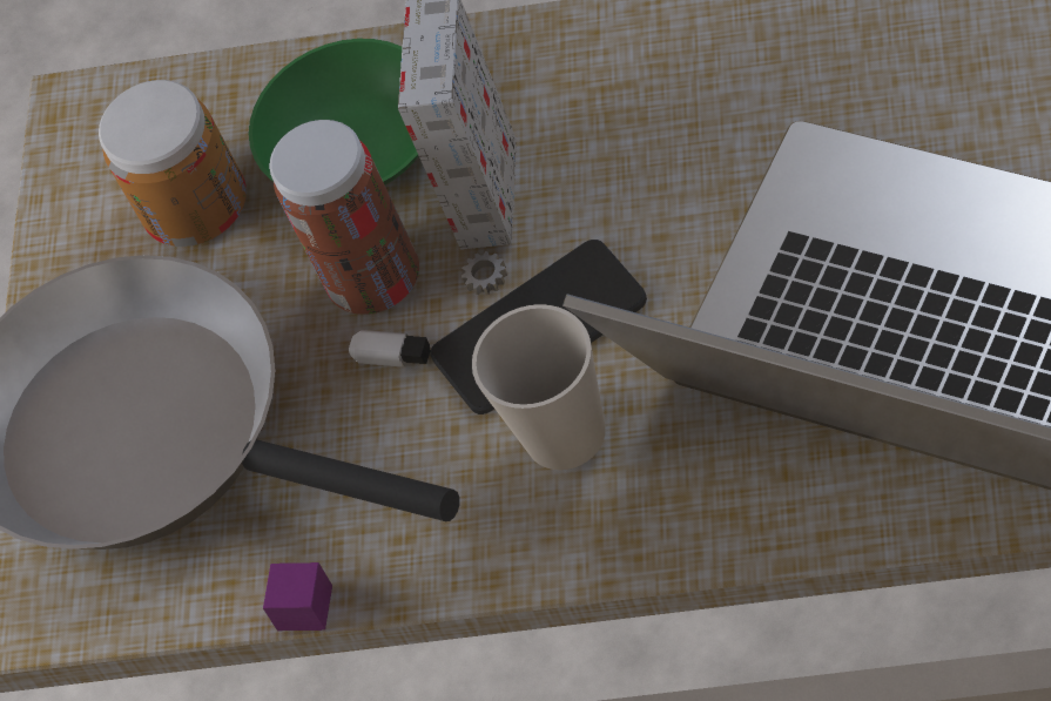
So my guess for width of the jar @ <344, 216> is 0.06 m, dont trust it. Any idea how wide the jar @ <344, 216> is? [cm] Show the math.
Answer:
Depth ≈ 215.4 cm
Edges: (299, 238), (389, 195)
Apparent size = √((389 - 299)² + (238 - 195)²) = 100 px
Focal length ≈ 3110 px
Actual size = depth × apparent size / focal length = 215.4 × 100 / 3110 = 6.9 cm
